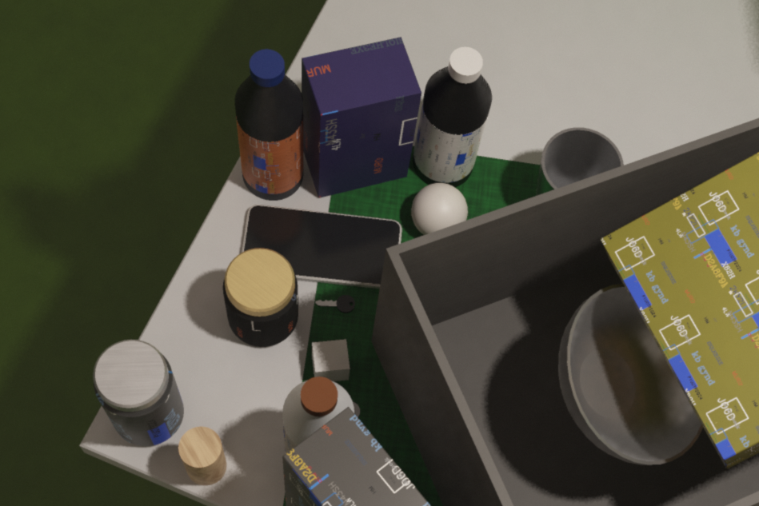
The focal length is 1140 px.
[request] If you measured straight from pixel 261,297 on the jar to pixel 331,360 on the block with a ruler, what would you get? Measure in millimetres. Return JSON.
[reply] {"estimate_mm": 96}
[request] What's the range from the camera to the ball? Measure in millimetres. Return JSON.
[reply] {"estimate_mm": 1119}
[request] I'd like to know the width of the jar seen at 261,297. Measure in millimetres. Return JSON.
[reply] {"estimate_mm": 67}
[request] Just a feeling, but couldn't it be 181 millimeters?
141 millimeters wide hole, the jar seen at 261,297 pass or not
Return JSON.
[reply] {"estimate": true}
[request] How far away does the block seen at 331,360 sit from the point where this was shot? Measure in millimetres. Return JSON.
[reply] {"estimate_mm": 1073}
